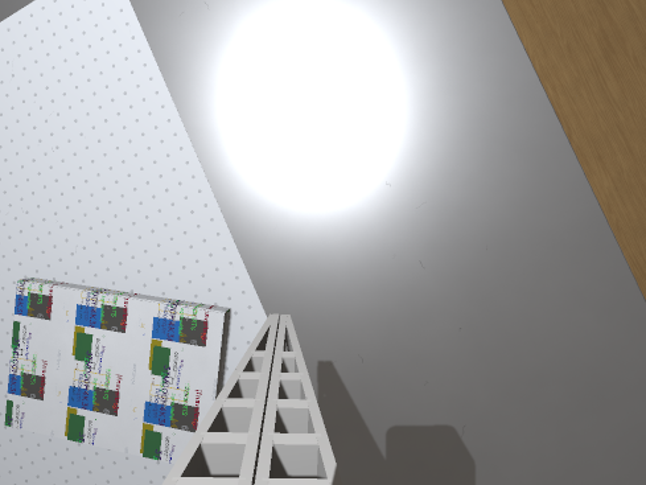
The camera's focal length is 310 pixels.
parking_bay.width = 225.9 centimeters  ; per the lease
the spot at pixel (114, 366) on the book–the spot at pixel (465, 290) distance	28.7 centimeters
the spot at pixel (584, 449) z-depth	24 centimeters
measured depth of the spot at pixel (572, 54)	84.6 centimeters
